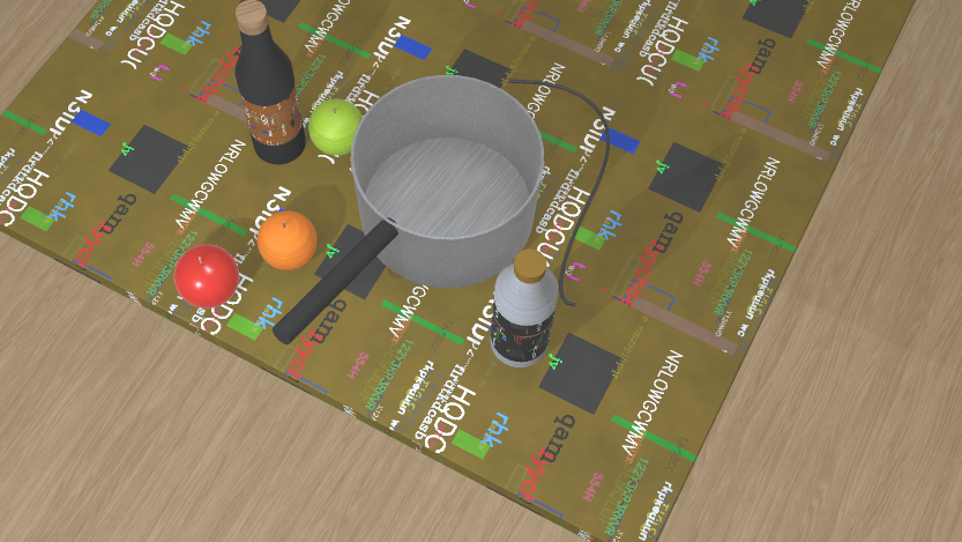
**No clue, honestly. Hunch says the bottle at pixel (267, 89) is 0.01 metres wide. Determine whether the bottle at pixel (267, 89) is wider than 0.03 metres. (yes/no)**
Yes

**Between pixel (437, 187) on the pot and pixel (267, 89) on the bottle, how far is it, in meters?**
0.23

